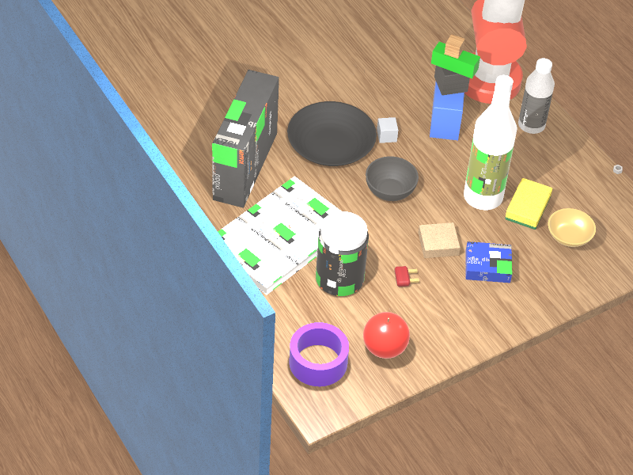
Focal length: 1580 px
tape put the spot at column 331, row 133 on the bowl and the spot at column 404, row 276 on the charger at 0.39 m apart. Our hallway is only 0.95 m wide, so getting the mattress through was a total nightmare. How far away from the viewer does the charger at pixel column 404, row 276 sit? around 2.88 m
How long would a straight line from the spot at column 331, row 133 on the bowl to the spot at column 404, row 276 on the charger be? 0.39 m
